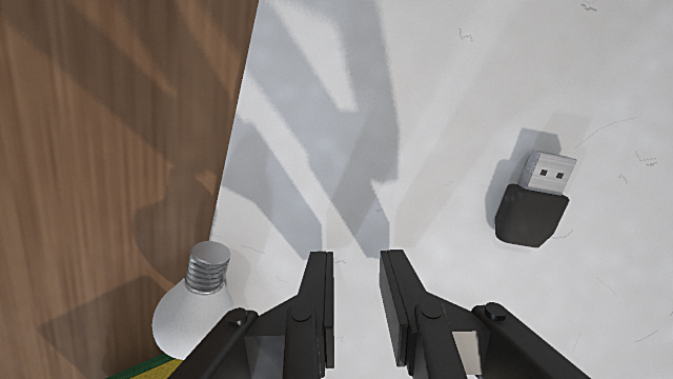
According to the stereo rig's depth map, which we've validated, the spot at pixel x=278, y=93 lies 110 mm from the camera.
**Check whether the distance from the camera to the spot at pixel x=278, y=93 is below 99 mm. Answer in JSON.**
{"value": false}

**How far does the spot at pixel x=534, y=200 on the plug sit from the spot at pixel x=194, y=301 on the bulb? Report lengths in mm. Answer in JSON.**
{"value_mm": 132}

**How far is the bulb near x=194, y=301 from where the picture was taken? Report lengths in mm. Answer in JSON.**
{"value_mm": 111}

